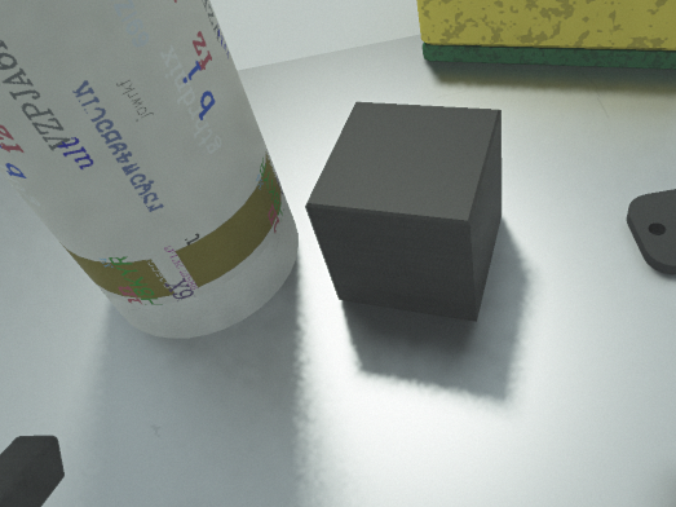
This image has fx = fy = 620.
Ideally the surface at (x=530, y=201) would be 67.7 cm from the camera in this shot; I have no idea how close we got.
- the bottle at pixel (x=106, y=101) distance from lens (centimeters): 10.8
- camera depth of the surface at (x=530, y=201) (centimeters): 16.4
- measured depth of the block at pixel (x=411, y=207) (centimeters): 12.3
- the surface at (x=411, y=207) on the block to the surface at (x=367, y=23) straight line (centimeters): 14
